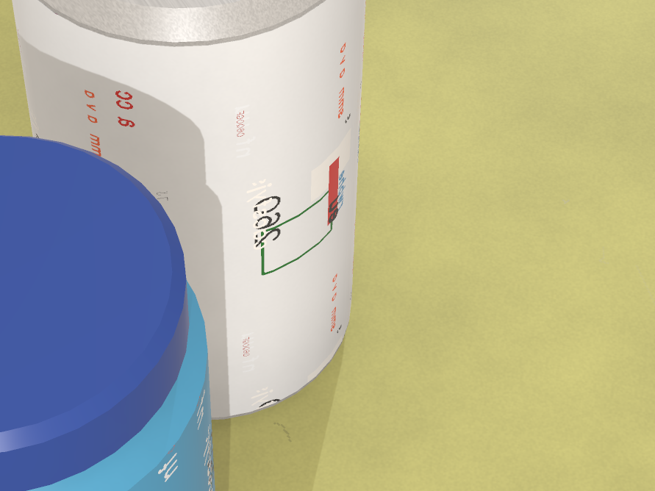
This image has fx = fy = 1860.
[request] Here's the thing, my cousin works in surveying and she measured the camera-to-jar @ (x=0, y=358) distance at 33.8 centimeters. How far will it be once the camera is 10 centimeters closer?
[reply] 23.8 centimeters
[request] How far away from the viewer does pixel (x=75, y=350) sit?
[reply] roughly 33.9 centimeters
